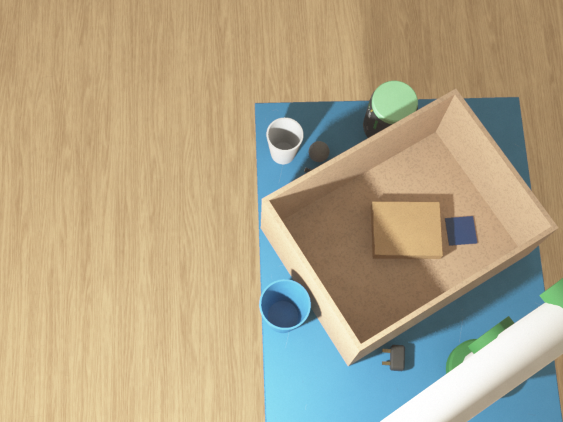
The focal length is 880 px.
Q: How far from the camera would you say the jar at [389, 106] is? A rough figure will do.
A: About 1.6 m.
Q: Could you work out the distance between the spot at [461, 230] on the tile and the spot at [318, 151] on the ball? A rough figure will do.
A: About 0.3 m.
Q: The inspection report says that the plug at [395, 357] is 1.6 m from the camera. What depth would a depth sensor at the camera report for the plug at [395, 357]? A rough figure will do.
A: 1.6 m.
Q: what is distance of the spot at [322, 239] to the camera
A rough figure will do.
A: About 1.7 m.
